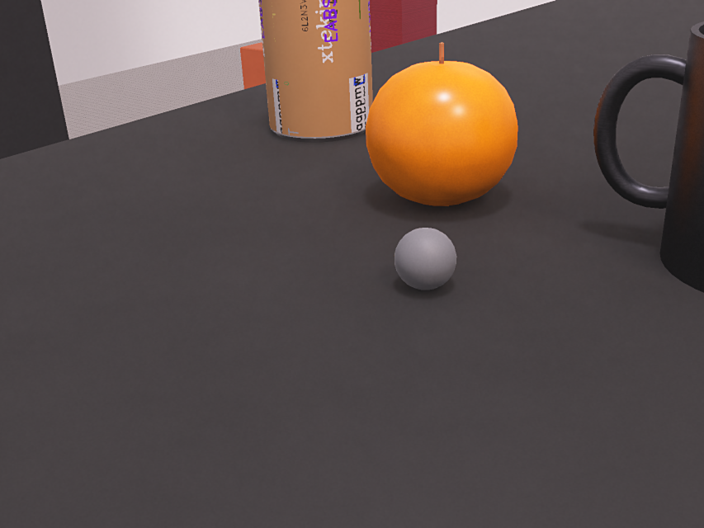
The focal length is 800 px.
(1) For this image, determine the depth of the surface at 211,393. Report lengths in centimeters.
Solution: 27.9
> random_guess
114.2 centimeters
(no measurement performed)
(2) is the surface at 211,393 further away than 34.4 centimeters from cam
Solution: no
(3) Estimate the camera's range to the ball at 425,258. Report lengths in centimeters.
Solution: 32.6
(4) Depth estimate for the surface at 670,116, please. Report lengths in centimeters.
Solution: 56.4
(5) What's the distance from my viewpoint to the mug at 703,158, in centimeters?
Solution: 31.3
